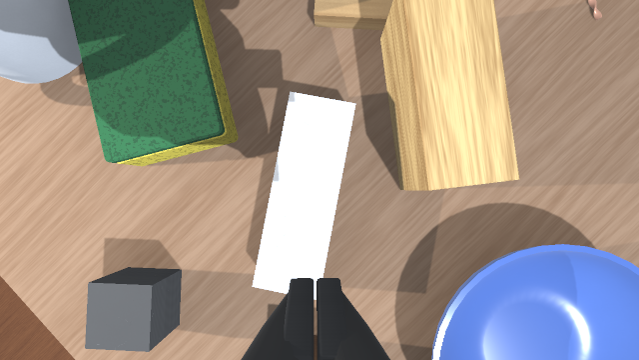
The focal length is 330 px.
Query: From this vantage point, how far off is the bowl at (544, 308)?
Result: around 18.9 cm
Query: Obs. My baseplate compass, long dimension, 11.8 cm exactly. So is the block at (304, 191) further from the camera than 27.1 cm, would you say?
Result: no
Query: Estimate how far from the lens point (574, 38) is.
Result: around 19.6 cm
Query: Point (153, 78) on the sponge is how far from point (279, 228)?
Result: around 10.2 cm
